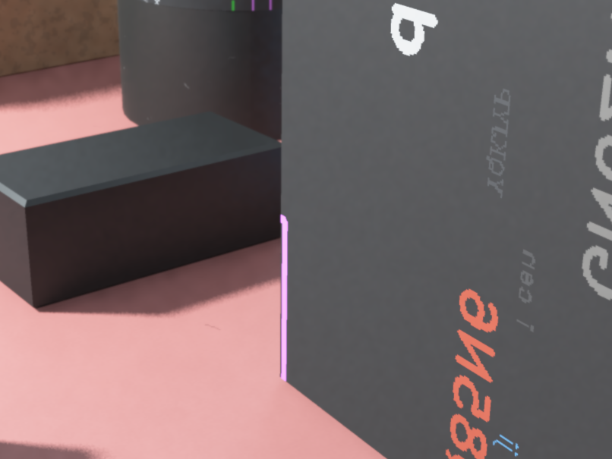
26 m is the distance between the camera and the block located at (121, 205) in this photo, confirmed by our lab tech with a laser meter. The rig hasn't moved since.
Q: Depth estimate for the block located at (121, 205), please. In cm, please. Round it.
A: That 26 m doesn't fit this picture. I'd estimate 26 centimeters.
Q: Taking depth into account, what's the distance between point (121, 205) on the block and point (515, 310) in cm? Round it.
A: About 12 centimeters
